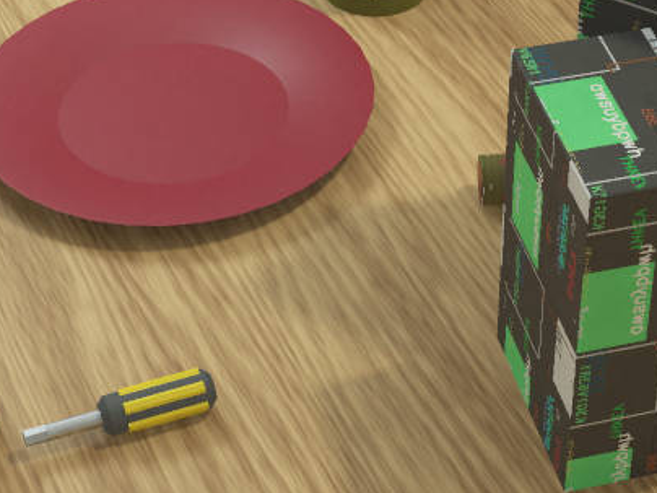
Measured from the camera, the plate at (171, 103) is 1015 mm away.
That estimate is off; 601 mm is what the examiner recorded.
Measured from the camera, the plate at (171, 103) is 601 mm away.
